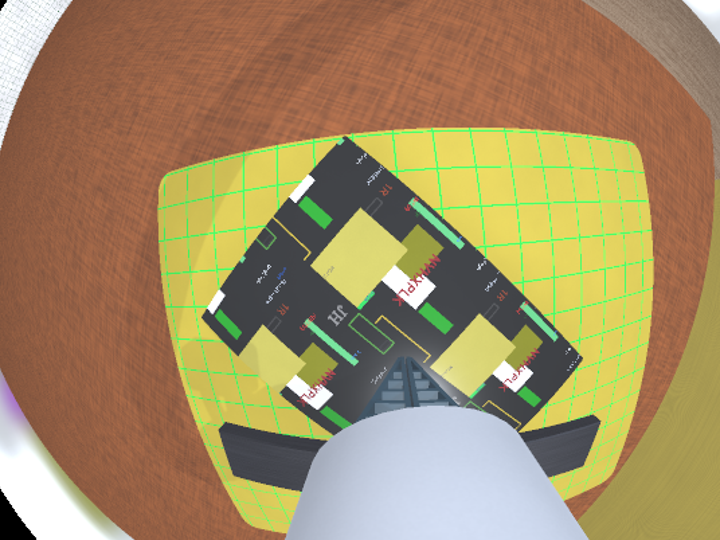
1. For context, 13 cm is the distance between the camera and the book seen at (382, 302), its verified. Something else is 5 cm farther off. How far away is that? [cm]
18
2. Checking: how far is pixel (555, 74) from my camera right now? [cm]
12.3
